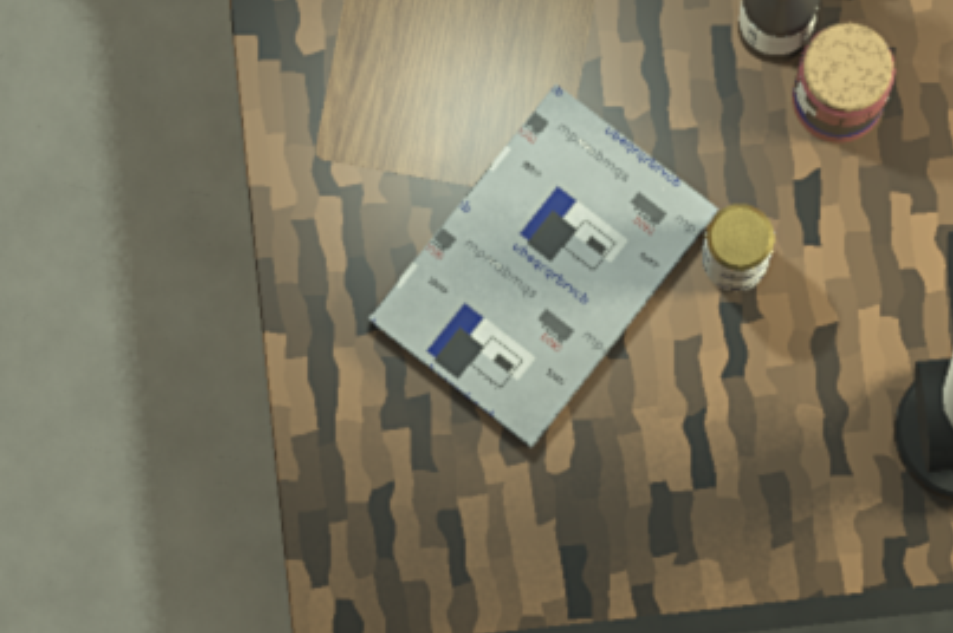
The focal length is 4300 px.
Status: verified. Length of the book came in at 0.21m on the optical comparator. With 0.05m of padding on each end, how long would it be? 0.31m
